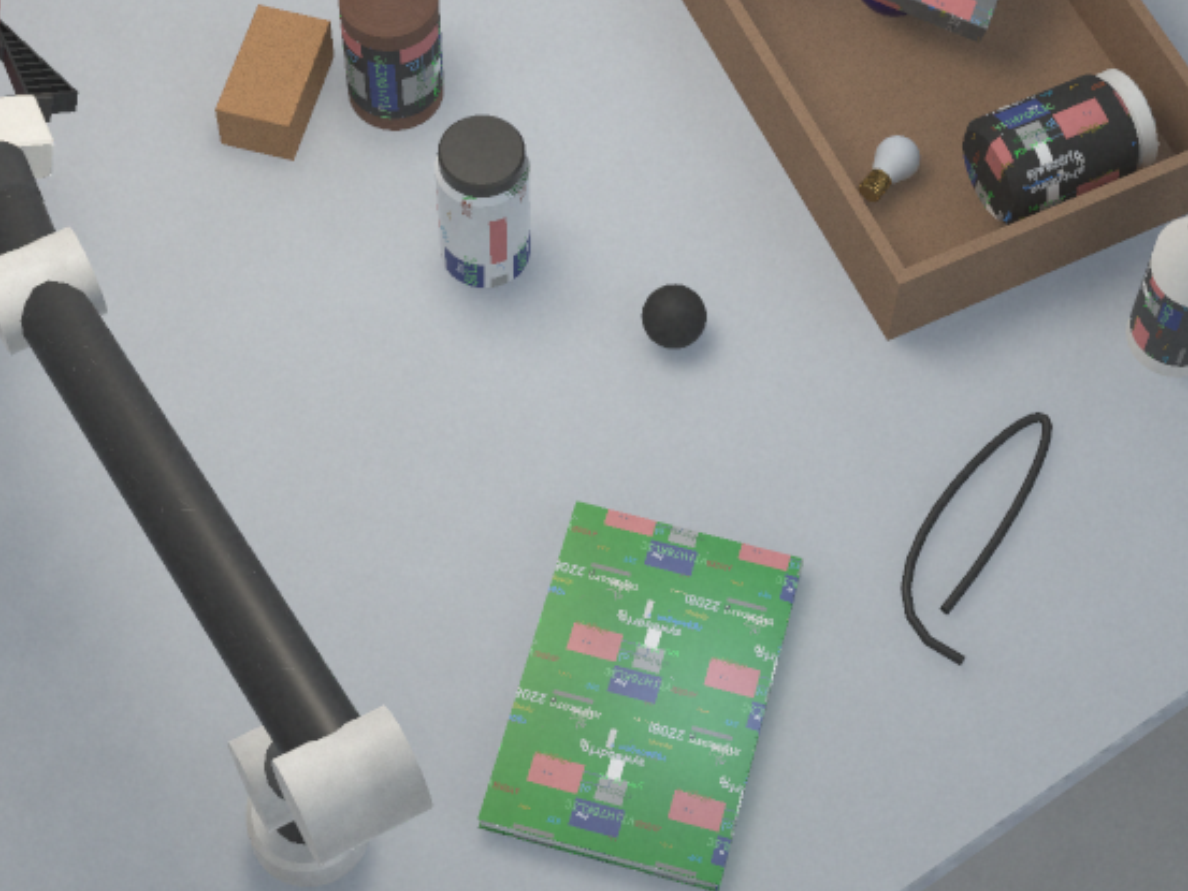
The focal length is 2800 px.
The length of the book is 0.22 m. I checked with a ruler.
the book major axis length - 0.22 m.
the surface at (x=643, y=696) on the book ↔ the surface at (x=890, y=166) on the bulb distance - 0.41 m.
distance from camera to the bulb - 1.91 m.
